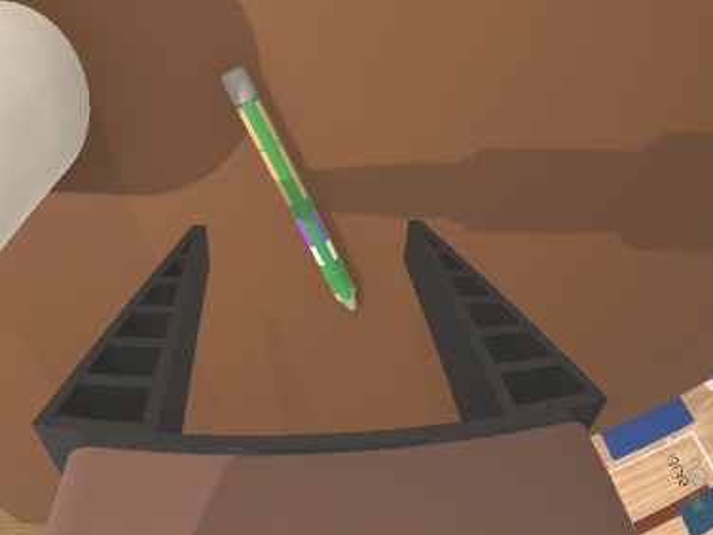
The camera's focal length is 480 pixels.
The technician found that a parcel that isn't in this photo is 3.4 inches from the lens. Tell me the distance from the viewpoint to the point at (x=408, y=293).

roughly 8.9 inches

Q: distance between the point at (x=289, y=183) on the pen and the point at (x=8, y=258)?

roughly 5.5 inches

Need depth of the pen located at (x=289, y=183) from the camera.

roughly 6.8 inches

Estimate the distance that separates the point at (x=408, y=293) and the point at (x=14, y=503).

roughly 16 inches

